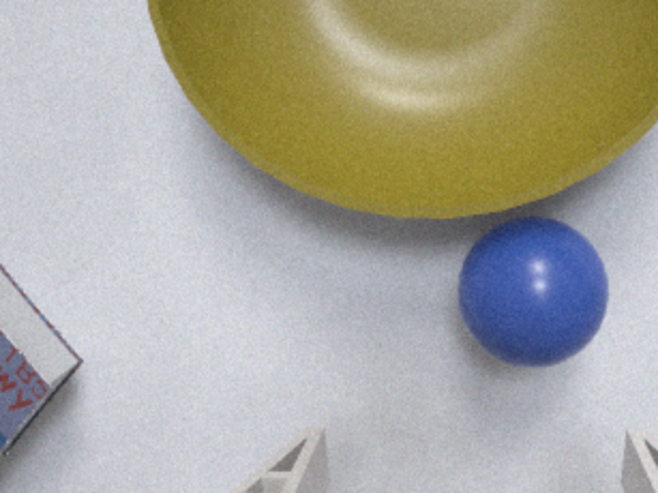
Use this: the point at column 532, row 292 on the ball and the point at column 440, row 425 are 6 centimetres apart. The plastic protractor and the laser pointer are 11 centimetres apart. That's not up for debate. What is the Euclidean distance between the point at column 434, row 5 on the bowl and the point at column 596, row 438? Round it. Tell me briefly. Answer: Straight line: 12 centimetres.
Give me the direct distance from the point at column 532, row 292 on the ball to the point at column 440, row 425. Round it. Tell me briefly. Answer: 6 centimetres
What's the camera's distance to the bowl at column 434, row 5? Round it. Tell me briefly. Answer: 15 centimetres from the camera.
